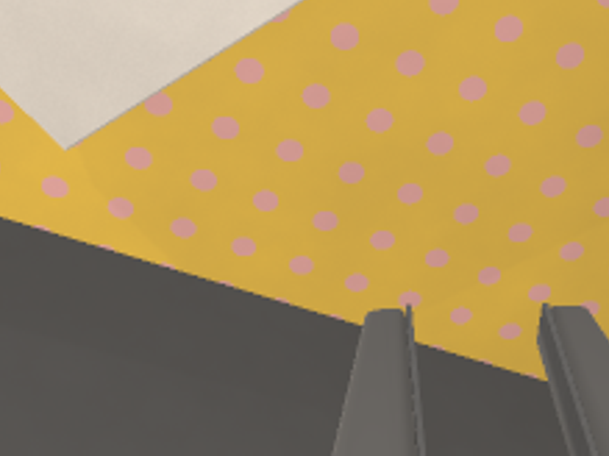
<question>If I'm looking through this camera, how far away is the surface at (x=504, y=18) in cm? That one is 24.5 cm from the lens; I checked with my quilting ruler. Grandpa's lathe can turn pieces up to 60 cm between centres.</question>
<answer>Using the given value, 24.5 cm.</answer>
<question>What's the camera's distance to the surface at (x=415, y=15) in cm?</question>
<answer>24.6 cm.</answer>
